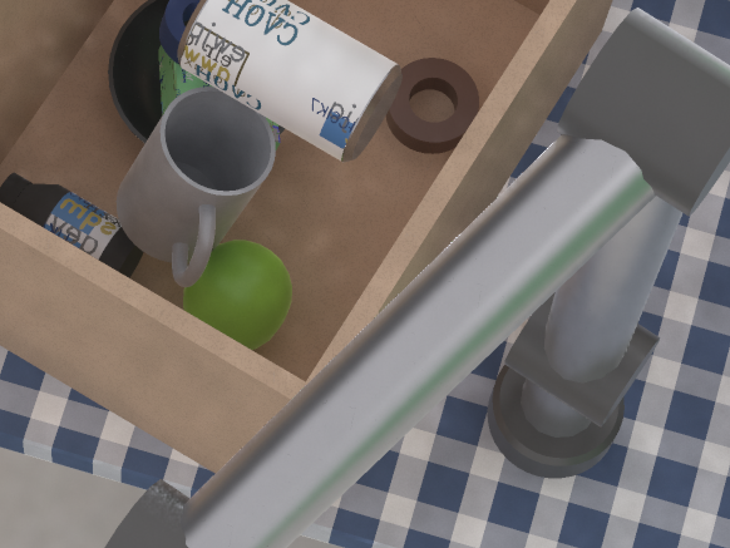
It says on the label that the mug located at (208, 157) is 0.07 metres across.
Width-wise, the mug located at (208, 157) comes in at 0.07 metres.
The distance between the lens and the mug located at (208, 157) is 1.8 metres.
